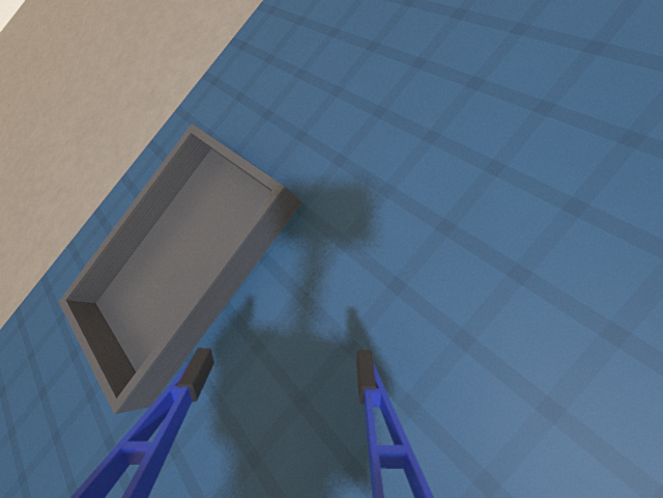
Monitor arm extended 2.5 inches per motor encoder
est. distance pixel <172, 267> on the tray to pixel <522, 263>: 10.7 inches
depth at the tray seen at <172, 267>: 10.7 inches
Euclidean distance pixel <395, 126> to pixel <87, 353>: 12 inches
